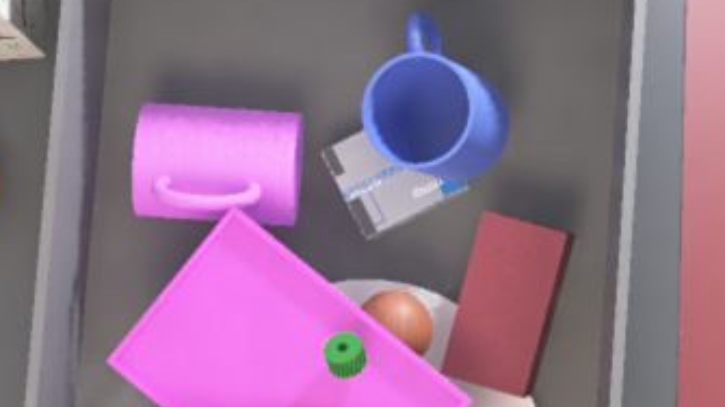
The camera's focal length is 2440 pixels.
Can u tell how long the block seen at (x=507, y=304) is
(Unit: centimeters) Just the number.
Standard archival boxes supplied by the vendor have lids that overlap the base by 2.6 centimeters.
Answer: 12
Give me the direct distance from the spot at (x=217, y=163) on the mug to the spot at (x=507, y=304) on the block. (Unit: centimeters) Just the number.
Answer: 23
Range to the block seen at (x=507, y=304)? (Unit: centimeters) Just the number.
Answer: 176
